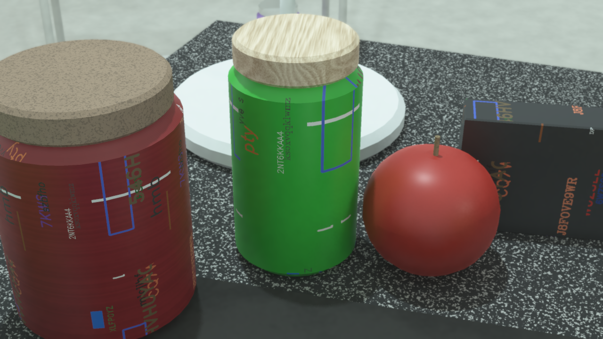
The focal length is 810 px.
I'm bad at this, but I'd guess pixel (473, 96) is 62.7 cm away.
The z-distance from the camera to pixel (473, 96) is 60 cm.
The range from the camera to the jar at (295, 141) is 36.9 cm.
